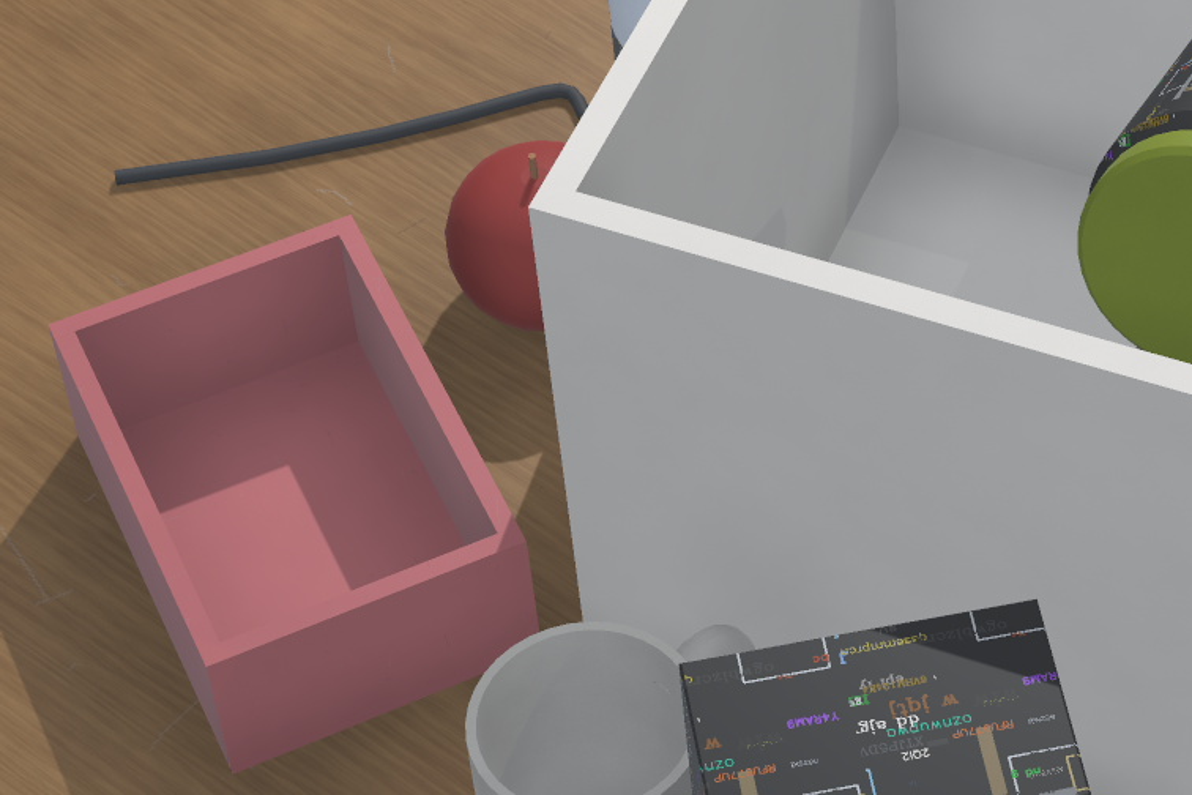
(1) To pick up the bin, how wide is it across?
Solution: 0.11 m
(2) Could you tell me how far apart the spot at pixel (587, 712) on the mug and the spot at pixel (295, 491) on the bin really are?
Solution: 0.19 m
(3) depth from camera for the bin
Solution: 1.39 m
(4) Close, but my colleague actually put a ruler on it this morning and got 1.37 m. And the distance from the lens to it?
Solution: 1.37 m
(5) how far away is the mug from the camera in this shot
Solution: 1.23 m
